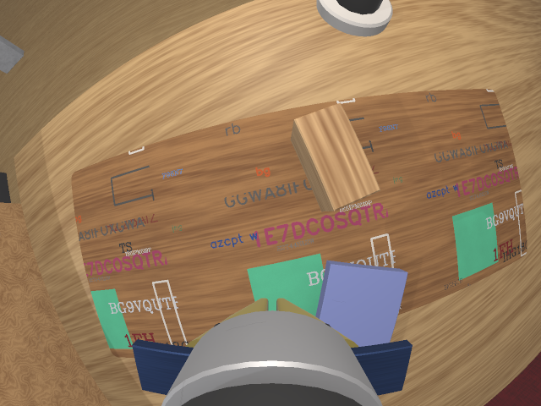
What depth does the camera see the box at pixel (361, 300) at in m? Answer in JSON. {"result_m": 0.212}
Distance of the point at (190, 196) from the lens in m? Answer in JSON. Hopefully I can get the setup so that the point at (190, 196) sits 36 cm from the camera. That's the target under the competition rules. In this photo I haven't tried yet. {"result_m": 0.24}
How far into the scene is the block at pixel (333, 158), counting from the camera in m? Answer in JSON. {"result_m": 0.18}
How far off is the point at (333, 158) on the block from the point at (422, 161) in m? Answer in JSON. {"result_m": 0.123}
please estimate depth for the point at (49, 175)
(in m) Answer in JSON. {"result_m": 0.248}
